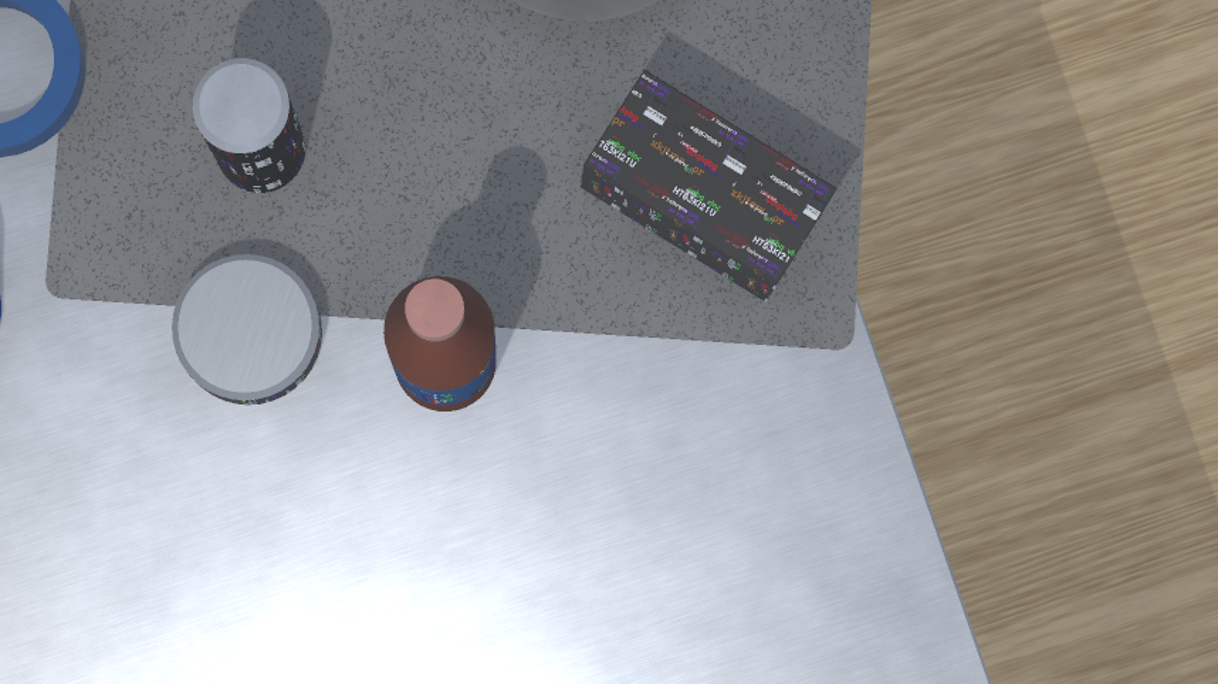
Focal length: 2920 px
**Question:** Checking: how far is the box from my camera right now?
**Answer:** 1.65 m

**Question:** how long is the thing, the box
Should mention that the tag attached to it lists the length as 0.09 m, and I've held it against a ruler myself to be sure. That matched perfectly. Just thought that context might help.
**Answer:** 0.09 m

